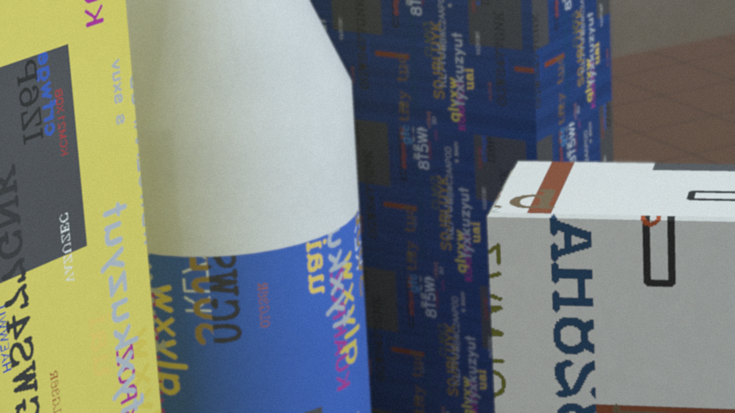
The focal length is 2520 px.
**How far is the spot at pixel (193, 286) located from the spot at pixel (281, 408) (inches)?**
1.7 inches

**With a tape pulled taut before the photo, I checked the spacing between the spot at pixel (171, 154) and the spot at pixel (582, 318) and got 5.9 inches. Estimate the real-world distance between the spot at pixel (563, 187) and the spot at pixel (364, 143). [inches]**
9 inches

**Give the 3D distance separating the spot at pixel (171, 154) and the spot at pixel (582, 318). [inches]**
5.9 inches

